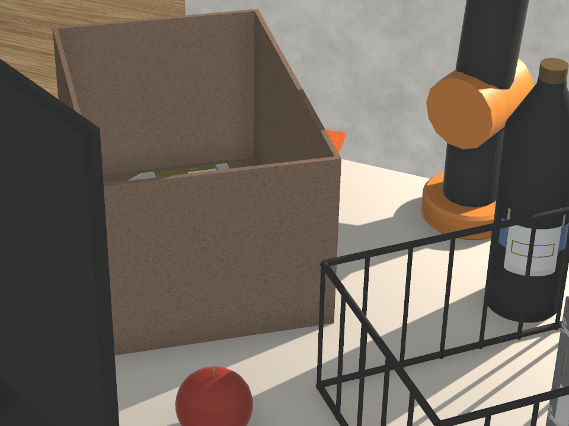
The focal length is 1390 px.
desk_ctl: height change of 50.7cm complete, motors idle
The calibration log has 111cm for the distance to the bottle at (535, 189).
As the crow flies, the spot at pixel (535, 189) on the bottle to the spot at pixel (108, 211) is 33.8cm.
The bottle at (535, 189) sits 111cm from the camera.
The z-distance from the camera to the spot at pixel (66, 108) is 77.5cm.
